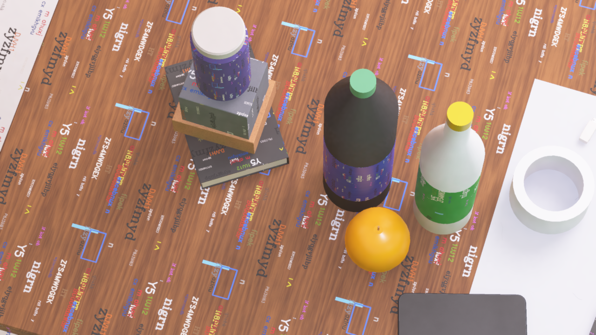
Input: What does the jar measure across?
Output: About 0.07 meters
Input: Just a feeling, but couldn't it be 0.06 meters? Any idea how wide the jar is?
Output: About 0.07 meters
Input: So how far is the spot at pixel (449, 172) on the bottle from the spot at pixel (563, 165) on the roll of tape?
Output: About 0.25 meters
